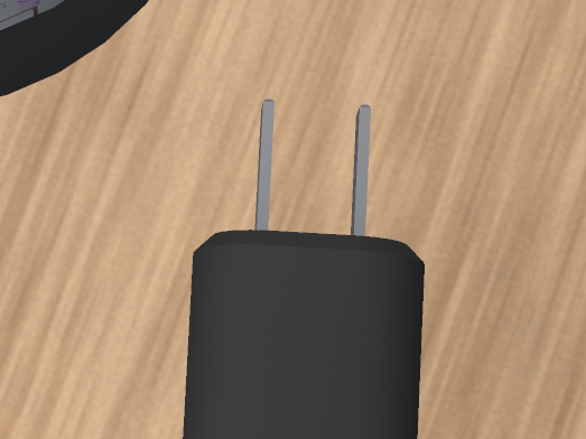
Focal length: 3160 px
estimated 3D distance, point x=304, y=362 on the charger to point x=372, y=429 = 1.2 cm
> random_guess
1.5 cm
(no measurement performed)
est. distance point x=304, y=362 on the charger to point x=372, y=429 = 1.2 cm
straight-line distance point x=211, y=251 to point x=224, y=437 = 2.4 cm
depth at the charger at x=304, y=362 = 40.2 cm
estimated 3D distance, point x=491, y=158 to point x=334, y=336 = 4.2 cm
